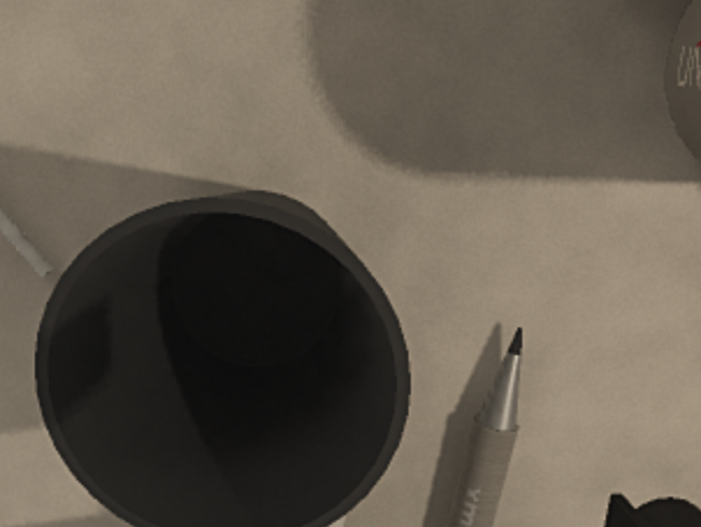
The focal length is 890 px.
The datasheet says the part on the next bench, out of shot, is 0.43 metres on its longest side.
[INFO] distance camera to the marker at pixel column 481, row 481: 0.281 metres
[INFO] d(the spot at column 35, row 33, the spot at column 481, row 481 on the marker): 0.191 metres
